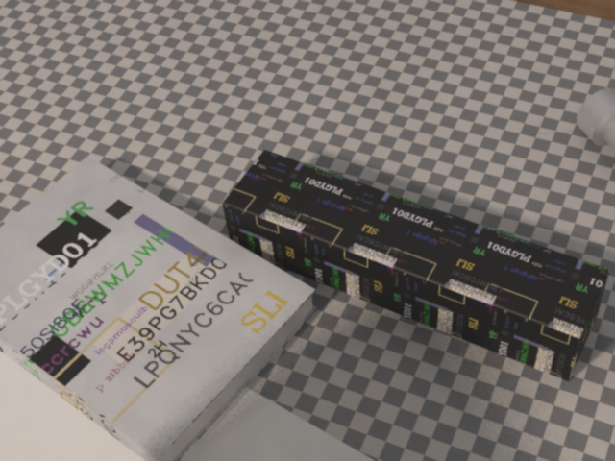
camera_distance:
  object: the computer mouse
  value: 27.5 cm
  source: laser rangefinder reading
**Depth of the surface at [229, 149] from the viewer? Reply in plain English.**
Maybe 61.4 cm.

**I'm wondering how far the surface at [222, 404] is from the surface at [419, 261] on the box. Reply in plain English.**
It comes to 12.4 cm.

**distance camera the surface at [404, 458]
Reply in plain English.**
Depth: 46.8 cm.

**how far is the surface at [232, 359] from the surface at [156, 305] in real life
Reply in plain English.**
That's roughly 5.5 cm.

